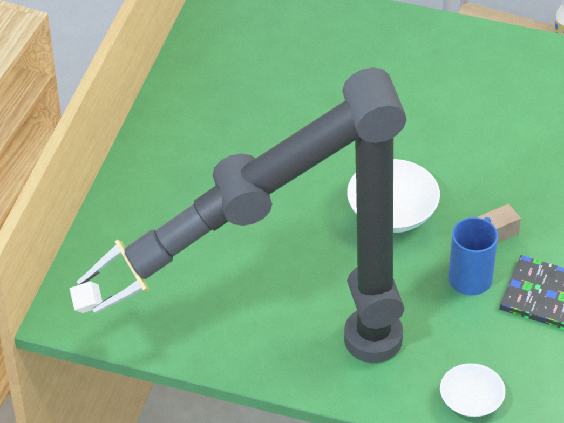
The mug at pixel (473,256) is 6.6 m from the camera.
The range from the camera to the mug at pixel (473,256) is 6.6 m.
